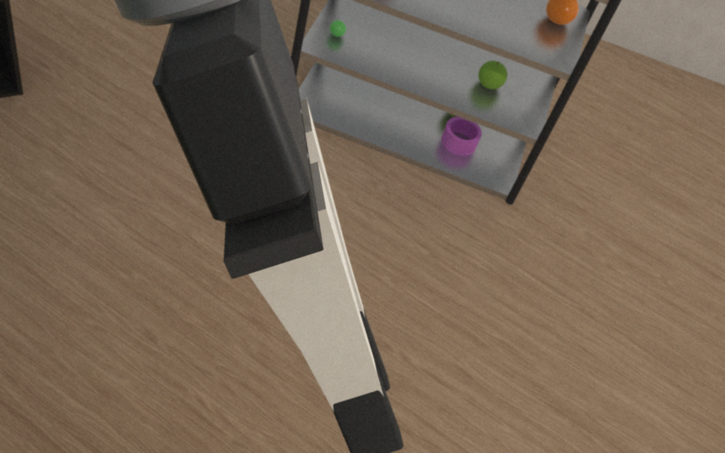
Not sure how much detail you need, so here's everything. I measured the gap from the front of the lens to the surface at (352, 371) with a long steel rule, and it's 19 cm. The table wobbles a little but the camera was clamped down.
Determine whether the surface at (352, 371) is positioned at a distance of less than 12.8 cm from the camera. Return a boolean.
false

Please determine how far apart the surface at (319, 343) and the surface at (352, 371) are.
Straight line: 1.2 cm.

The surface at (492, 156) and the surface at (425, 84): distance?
23.3 cm

